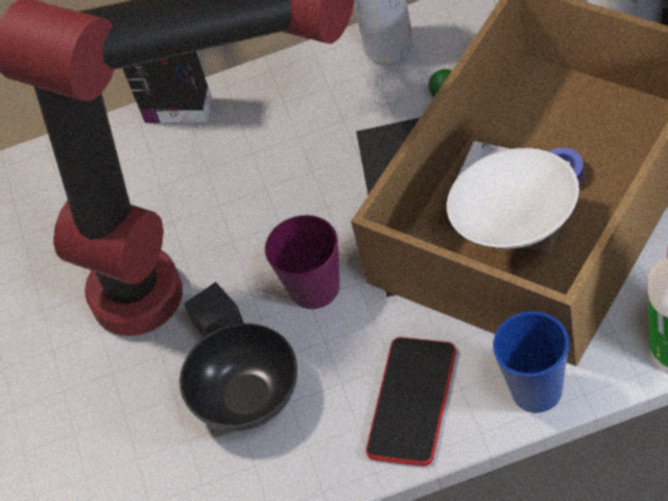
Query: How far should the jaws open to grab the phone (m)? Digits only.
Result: 0.07
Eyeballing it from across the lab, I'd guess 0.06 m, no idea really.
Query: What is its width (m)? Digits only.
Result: 0.07
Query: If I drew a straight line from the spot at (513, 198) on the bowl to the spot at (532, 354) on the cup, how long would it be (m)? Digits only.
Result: 0.18
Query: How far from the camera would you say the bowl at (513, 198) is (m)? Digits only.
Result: 1.83
